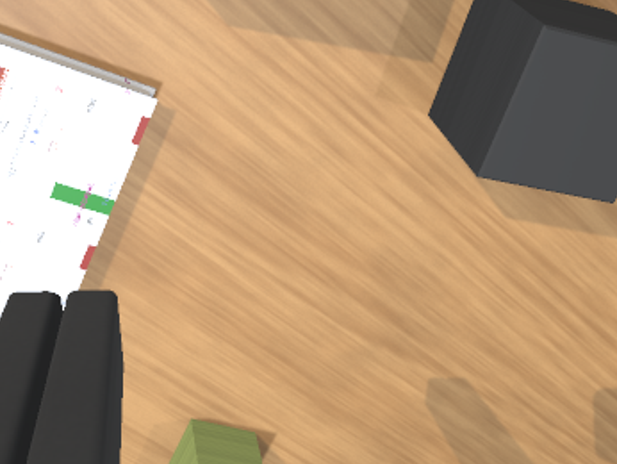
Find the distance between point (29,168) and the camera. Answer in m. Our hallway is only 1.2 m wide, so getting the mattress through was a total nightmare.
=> Maybe 0.325 m.
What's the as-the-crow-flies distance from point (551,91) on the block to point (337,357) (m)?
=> roughly 0.161 m
